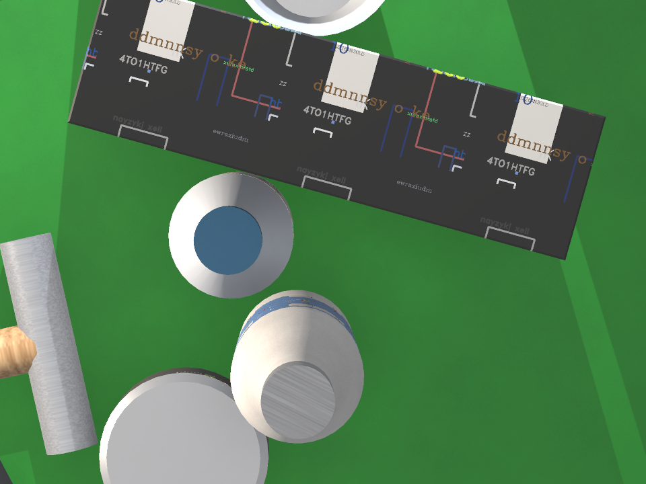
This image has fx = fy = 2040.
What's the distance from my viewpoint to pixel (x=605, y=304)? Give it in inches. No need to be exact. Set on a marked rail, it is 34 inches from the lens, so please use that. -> 34
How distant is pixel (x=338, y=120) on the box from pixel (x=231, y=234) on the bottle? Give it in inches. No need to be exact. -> 5
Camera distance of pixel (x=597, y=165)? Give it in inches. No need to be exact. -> 34
